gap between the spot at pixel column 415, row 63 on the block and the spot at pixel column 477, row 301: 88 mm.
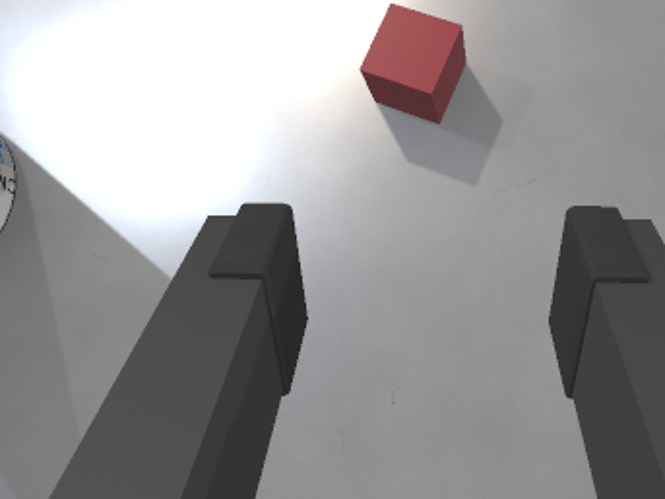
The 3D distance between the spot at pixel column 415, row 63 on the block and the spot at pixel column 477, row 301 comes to 88 mm.
